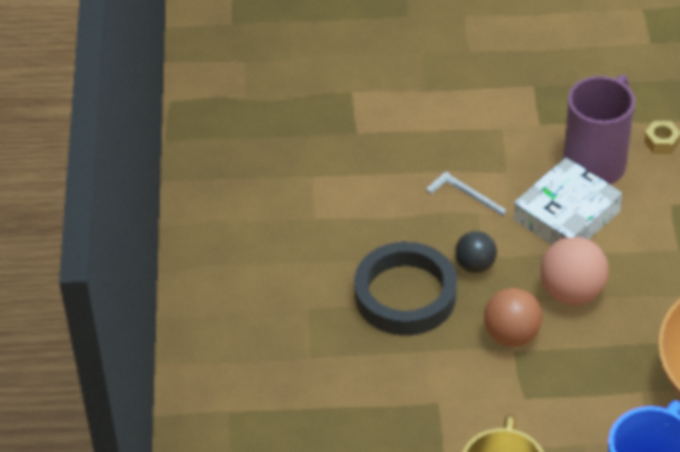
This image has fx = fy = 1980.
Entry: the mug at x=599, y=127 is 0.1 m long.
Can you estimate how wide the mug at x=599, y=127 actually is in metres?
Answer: approx. 0.06 m
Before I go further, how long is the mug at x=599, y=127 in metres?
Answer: 0.1 m
